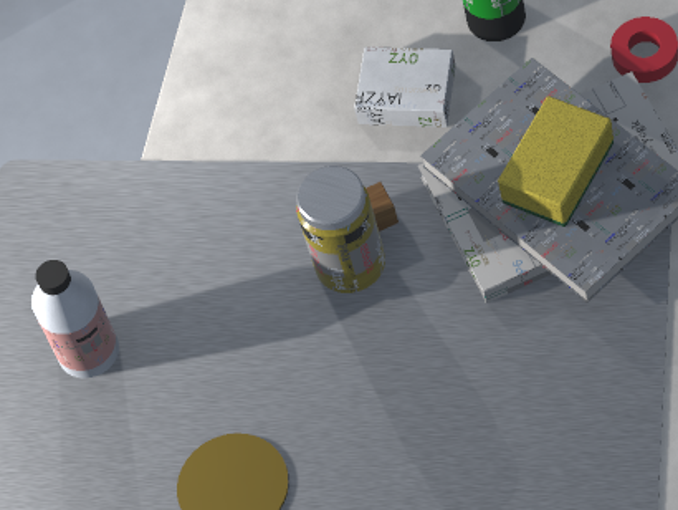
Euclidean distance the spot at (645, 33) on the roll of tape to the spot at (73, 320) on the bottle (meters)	0.64
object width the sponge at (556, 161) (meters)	0.07
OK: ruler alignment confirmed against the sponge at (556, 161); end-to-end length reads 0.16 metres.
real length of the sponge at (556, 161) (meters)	0.16
